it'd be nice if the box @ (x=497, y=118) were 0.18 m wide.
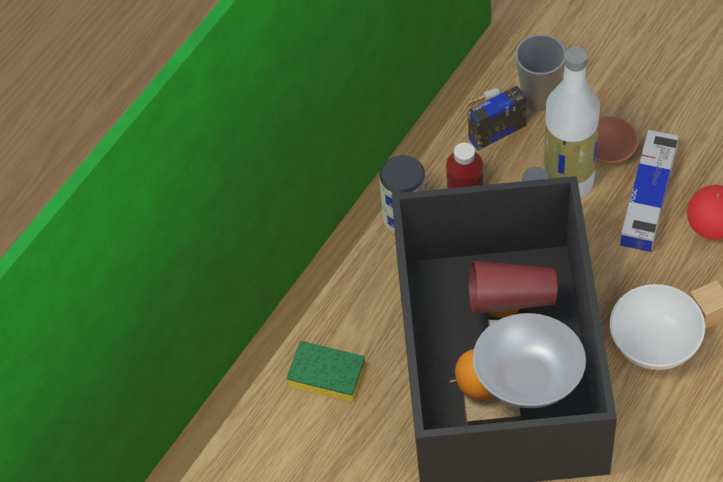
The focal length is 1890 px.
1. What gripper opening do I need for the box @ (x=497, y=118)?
About 0.1 m across.
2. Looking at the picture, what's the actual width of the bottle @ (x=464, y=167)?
About 0.05 m across.
